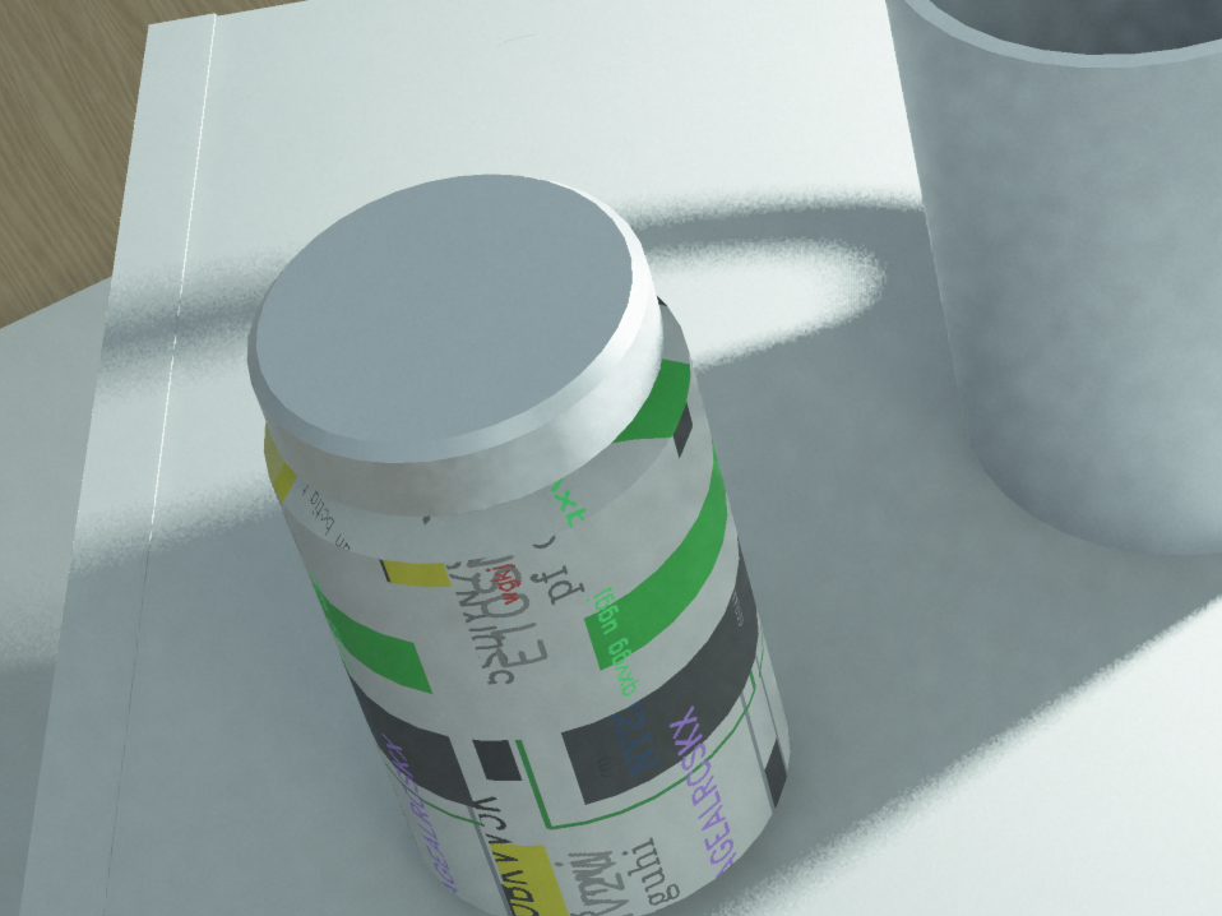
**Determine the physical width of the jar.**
~0.063 m

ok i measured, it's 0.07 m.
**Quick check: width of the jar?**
0.07 m

